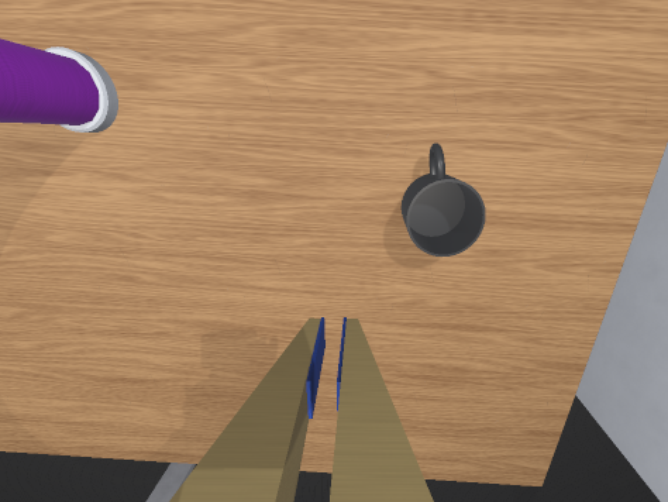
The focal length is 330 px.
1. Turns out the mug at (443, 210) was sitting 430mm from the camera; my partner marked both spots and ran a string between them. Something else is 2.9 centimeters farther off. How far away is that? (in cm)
45.9 centimeters
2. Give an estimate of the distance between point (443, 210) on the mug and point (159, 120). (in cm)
37.6 centimeters
